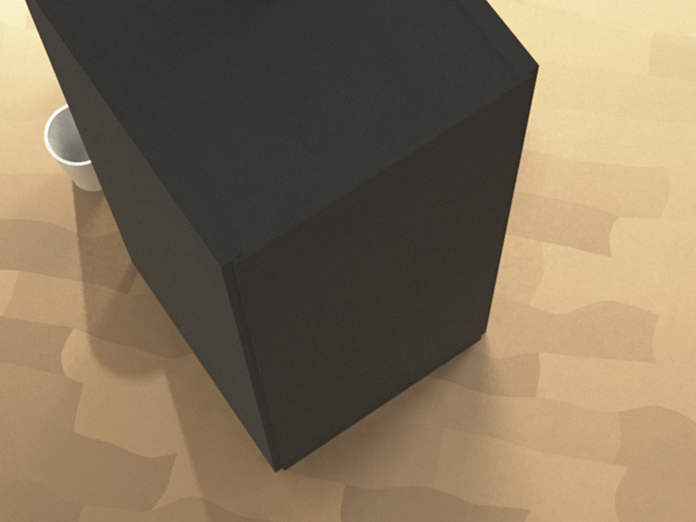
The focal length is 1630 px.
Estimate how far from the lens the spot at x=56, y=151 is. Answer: 171.7 centimeters.
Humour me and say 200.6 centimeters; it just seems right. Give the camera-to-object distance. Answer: 171.7 centimeters.
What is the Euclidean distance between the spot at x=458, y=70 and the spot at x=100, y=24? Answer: 25.5 centimeters.
